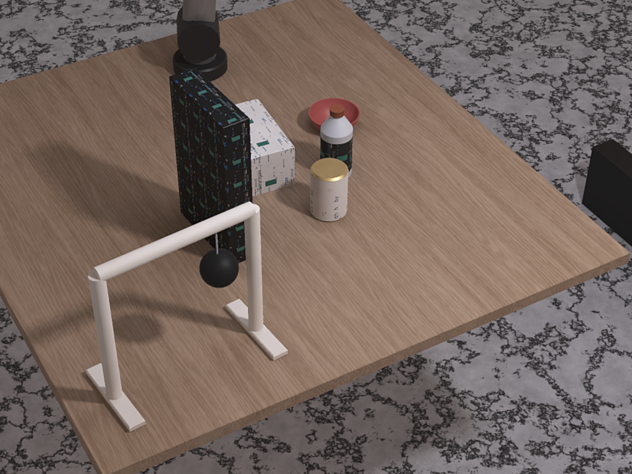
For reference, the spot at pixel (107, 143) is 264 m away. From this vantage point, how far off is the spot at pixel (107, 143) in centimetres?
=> I think there's been a mix-up: it looks like 264 centimetres, not 264 m.
